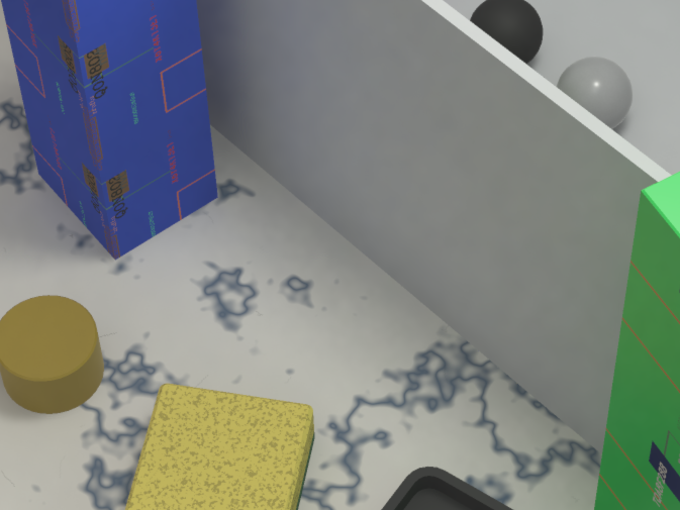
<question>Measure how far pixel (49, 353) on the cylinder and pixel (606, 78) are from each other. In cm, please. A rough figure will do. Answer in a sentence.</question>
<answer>As the crow flies, pixel (49, 353) on the cylinder to pixel (606, 78) is 31cm.</answer>
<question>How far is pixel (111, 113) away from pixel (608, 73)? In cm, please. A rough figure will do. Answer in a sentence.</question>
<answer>A string stretched from pixel (111, 113) to pixel (608, 73) would measure 26cm.</answer>
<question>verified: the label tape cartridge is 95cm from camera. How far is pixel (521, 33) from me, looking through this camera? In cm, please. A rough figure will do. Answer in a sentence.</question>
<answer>The camera sees pixel (521, 33) at a depth of 117cm.</answer>
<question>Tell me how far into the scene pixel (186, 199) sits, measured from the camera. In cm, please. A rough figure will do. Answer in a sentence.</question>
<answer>The z-distance from the camera to pixel (186, 199) is 114cm.</answer>
